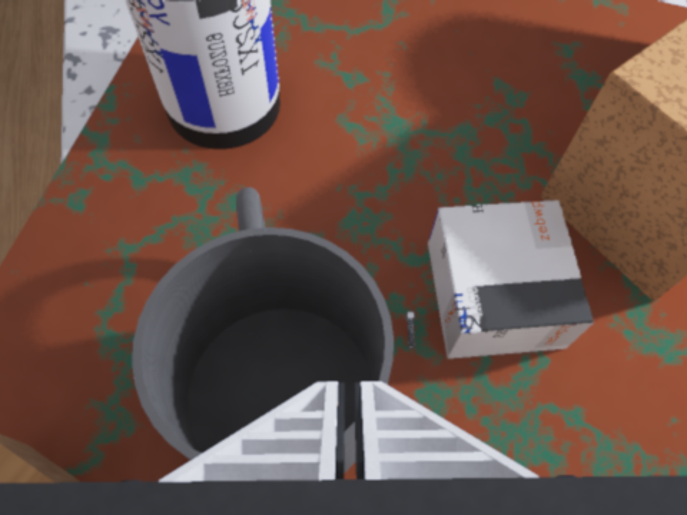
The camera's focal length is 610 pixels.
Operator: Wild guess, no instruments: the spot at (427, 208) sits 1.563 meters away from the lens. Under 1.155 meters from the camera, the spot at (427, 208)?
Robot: yes
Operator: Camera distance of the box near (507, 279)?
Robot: That's 0.271 meters.
